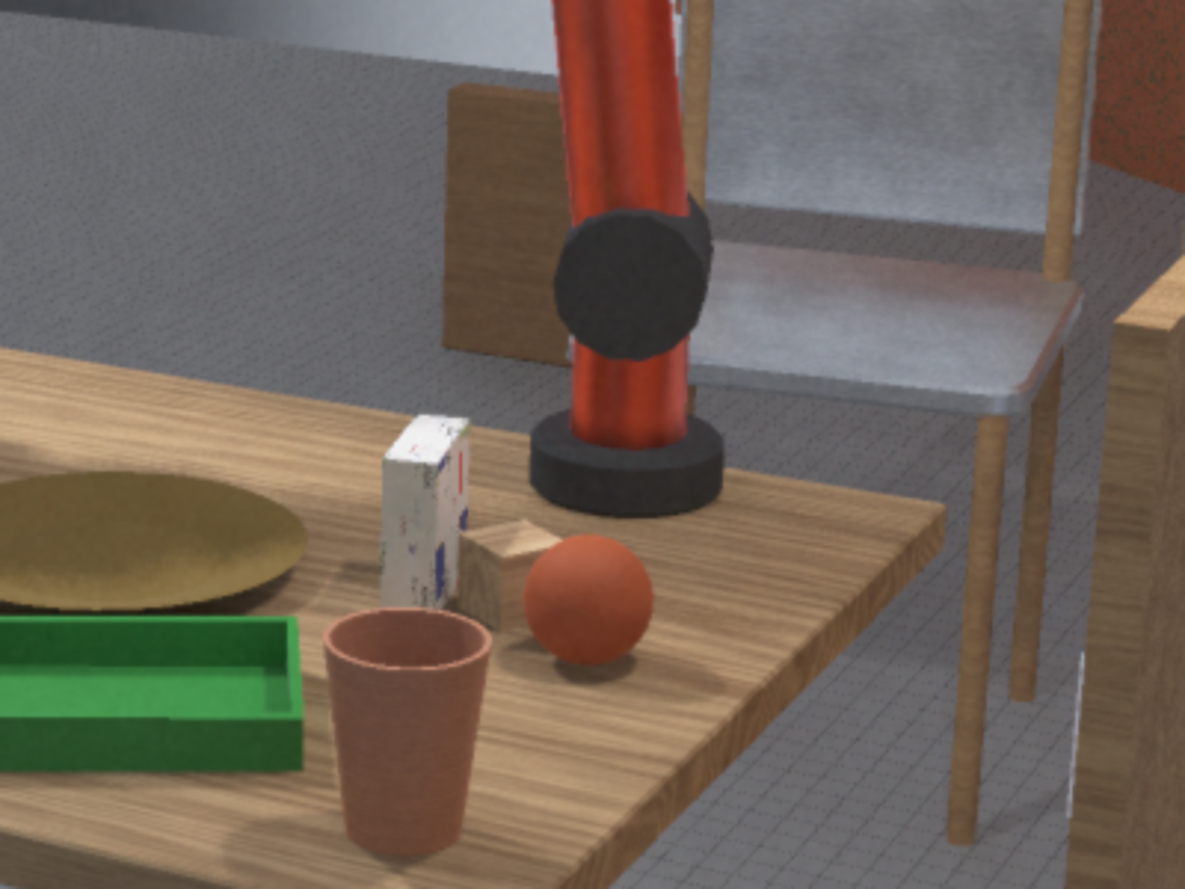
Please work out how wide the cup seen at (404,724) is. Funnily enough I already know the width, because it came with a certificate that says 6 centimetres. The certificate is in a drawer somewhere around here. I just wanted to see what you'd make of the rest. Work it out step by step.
Physical span = 6.0 cm (from the question)
Answer: 6.0 cm
